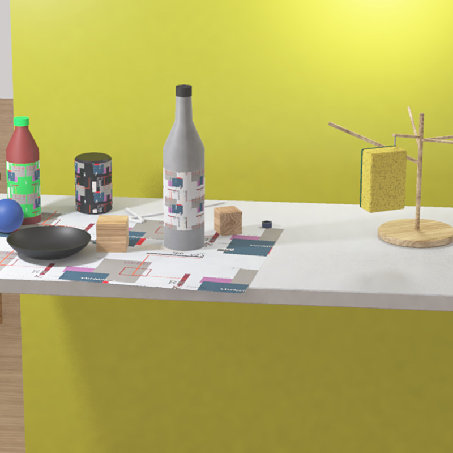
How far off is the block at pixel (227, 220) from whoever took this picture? about 3.09 metres
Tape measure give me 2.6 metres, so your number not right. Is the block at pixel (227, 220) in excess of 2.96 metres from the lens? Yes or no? no
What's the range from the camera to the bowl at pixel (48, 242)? about 2.57 metres
